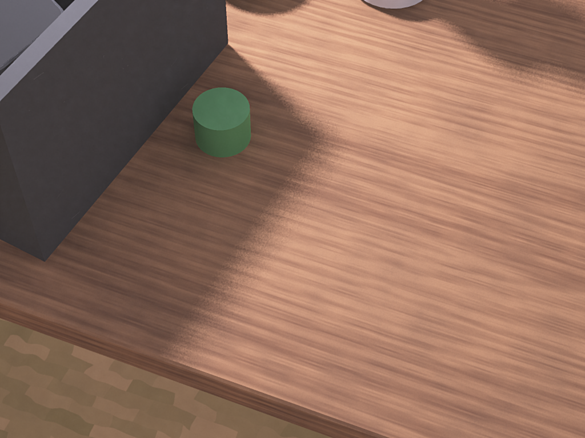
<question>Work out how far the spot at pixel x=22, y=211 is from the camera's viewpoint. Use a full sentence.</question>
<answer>The distance between the lens and the spot at pixel x=22, y=211 is 755mm.</answer>
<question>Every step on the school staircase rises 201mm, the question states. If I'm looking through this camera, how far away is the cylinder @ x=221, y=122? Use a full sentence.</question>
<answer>The cylinder @ x=221, y=122 has a depth from the camera of 839mm.</answer>
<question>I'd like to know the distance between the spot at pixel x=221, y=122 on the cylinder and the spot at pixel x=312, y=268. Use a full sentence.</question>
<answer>Going straight from the spot at pixel x=221, y=122 on the cylinder to the spot at pixel x=312, y=268 covers 137mm.</answer>
